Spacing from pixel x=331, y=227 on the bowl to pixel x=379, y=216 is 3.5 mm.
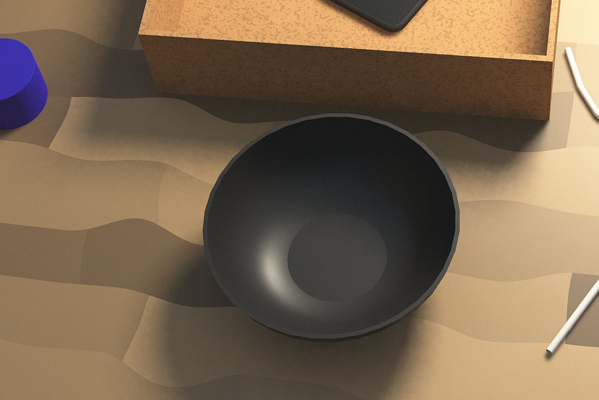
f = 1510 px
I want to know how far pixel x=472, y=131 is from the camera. 112.1 centimetres.
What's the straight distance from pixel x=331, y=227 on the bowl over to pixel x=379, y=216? About 3.5 centimetres, going by the photo. Is 3.5 mm a typo?
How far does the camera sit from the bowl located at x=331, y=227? 108.8 centimetres.
